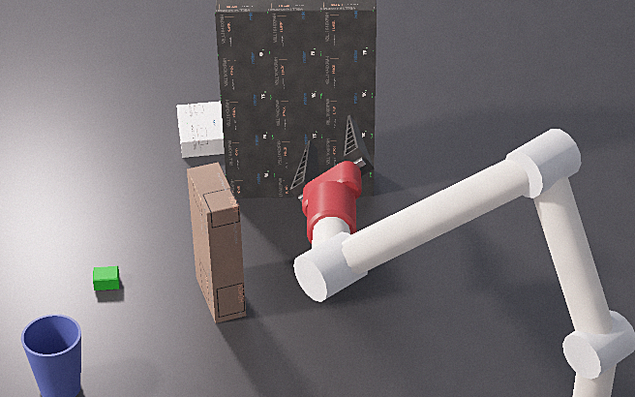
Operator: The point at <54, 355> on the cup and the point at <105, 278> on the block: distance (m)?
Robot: It comes to 0.21 m.
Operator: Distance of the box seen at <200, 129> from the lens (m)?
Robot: I'd say 2.06 m.
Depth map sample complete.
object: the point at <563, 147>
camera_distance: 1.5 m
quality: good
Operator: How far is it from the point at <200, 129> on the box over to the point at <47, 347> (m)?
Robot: Straight line: 0.47 m.
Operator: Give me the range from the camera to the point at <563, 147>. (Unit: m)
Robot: I'll go with the given 1.5 m.
